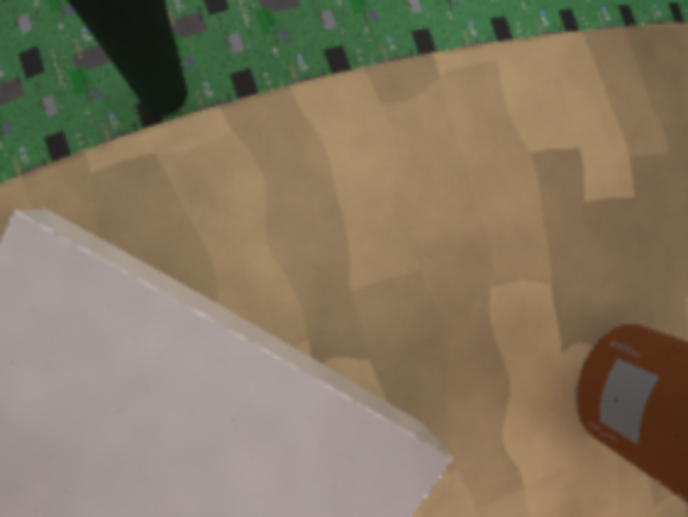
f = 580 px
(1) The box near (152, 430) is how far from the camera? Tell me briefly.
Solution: The camera is 16.3 cm from the box near (152, 430).
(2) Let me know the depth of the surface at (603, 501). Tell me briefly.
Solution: I'd say 24.5 cm.
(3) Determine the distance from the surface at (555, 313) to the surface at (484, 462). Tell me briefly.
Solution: About 6.7 cm apart.
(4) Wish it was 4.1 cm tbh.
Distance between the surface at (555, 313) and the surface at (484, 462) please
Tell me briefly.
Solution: 6.7 cm
